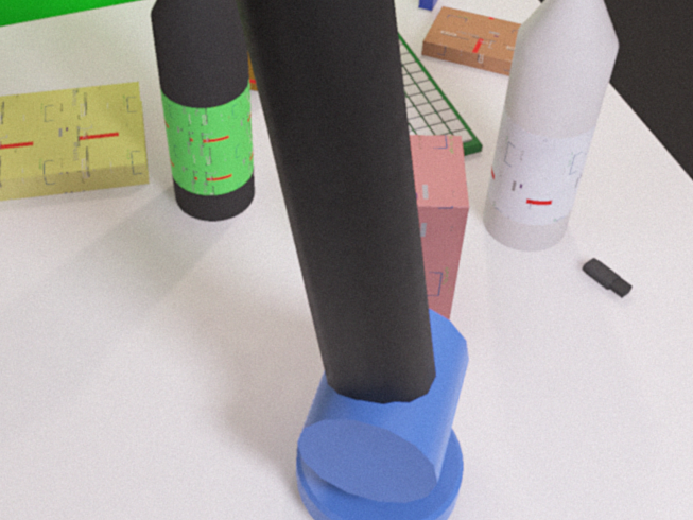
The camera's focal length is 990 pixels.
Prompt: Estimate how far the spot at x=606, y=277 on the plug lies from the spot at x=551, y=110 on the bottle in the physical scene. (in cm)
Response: Roughly 19.6 centimetres

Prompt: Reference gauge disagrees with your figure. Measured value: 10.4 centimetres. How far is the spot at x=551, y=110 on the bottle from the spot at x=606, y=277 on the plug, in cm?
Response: 10.4 centimetres

